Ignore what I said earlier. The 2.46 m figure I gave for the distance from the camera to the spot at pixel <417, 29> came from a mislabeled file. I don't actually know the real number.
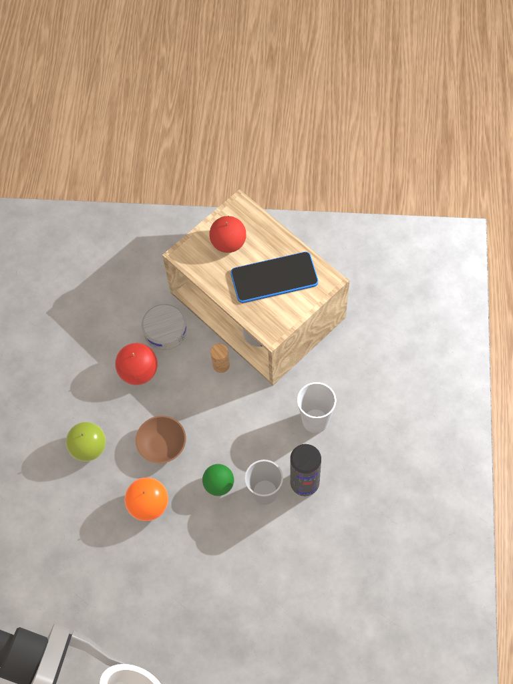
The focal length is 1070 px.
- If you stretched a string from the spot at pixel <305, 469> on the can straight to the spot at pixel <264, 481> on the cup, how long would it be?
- 0.15 m.
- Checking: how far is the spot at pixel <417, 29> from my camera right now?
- 3.38 m.
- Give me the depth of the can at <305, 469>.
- 1.81 m.
